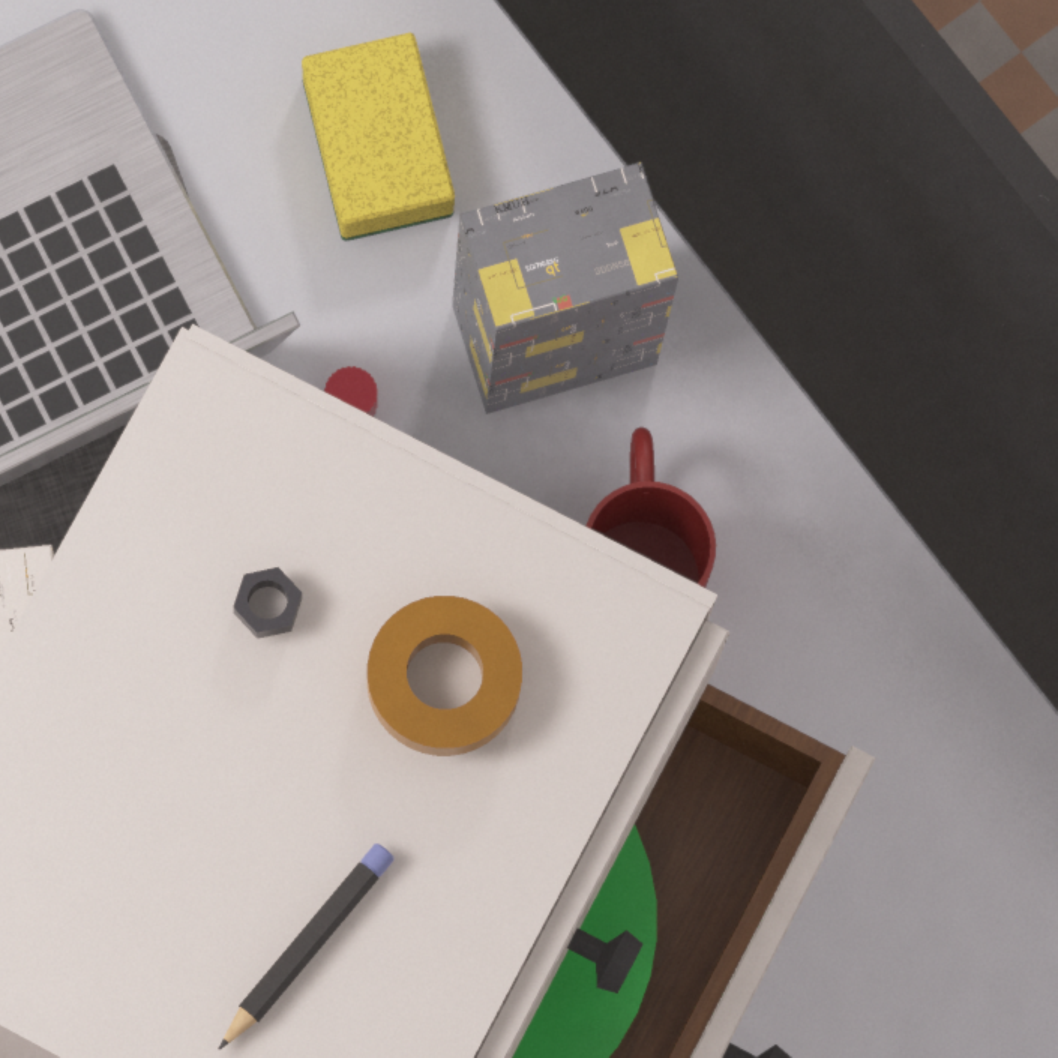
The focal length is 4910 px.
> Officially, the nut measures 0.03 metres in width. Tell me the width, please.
It's 0.03 metres, as stated.
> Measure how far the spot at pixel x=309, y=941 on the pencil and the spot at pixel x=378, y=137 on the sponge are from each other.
0.7 metres
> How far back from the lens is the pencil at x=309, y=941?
Depth: 2.1 metres.
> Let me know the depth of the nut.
2.14 metres.
